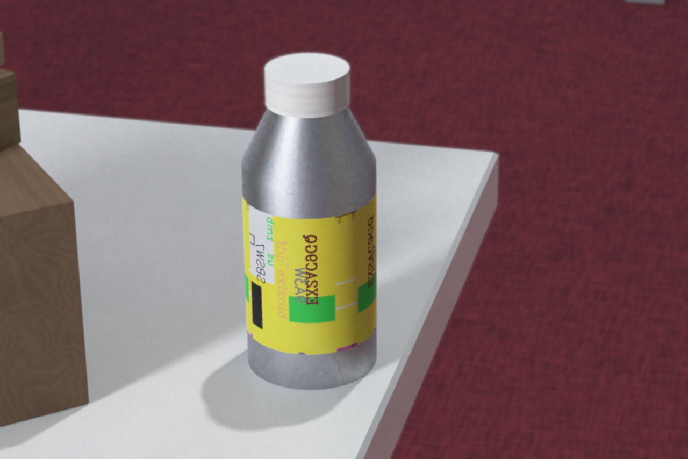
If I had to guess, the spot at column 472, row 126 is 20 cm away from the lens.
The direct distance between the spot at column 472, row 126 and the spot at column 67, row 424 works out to 226 cm.
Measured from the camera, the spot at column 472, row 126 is 292 cm away.
